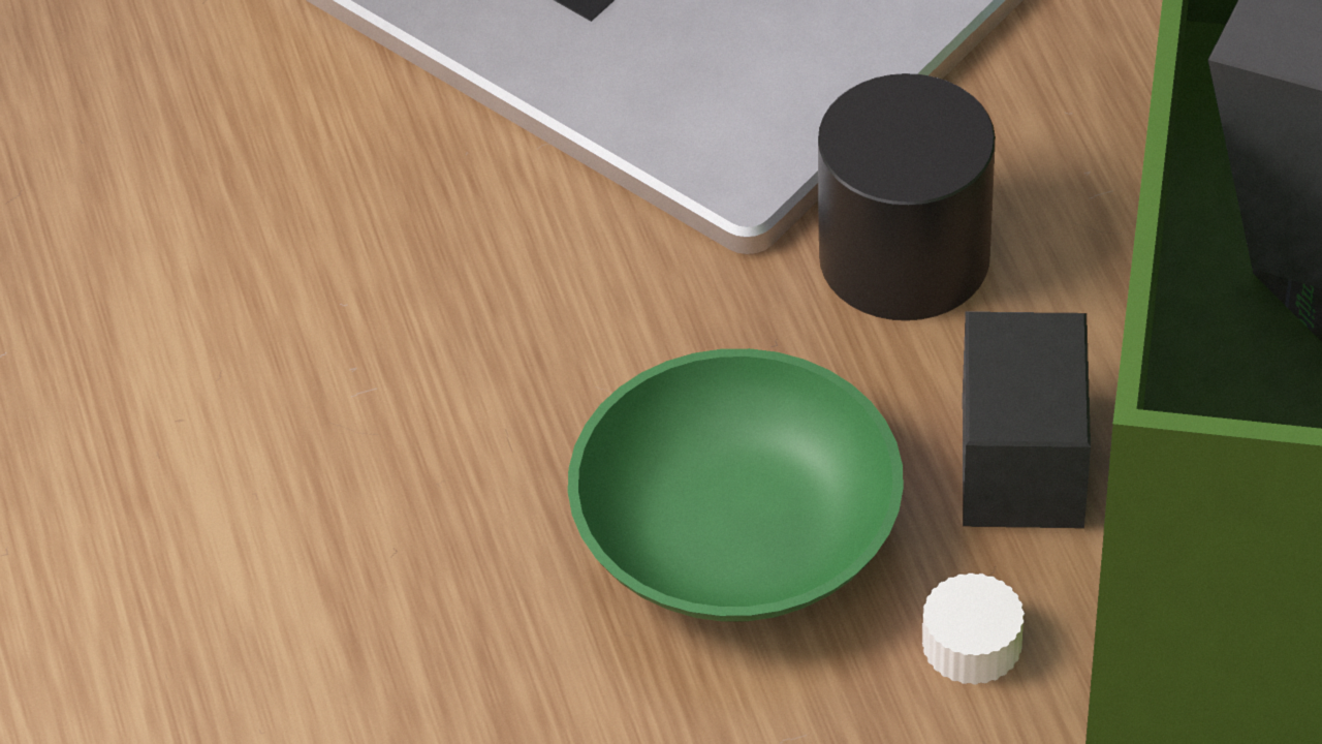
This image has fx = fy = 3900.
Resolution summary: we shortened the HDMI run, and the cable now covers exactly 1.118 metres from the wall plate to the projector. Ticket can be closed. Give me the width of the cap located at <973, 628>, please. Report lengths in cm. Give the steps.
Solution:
Depth ≈ 106.8 cm
Endpoints: (923, 628), (1021, 628)
Apparent size = 1021 − 923 = 98 px
Real size = depth × apparent size / focal length = 106.8 × 98 / 3900 = 2.7 cm
